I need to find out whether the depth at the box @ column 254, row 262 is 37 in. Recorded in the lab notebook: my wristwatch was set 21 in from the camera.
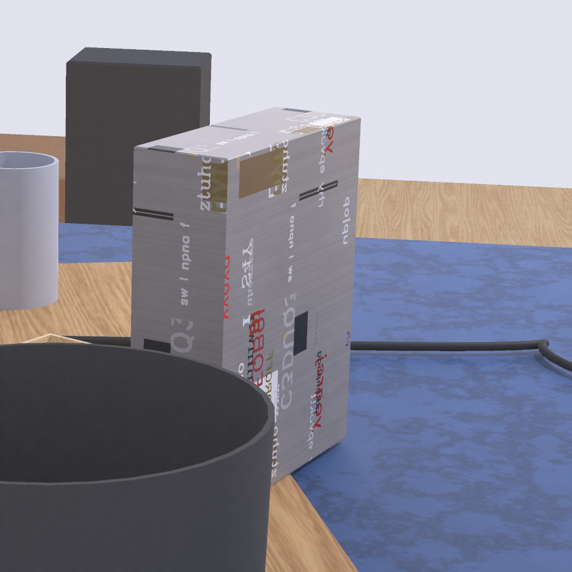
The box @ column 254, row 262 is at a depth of 40.7 in.
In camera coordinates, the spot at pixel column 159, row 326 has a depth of 40.6 in.
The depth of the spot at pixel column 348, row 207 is 44.6 in.
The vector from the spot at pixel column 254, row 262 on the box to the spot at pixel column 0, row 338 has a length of 14.9 in.
